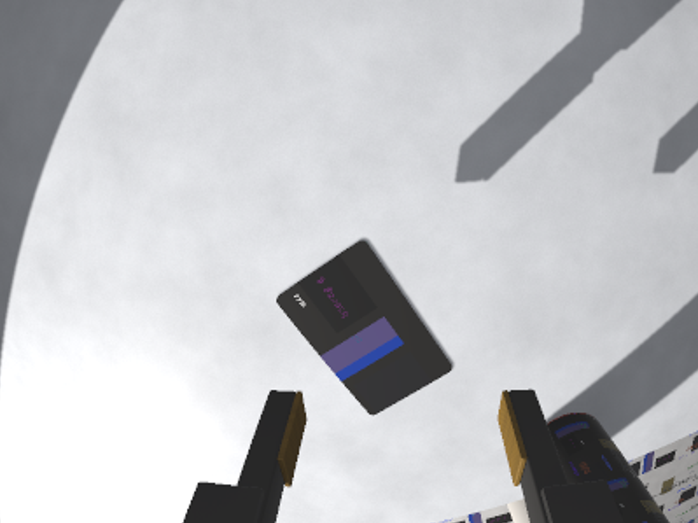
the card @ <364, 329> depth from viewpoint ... 0.217m.
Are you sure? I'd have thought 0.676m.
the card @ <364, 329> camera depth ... 0.217m.
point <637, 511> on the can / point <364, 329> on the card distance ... 0.163m.
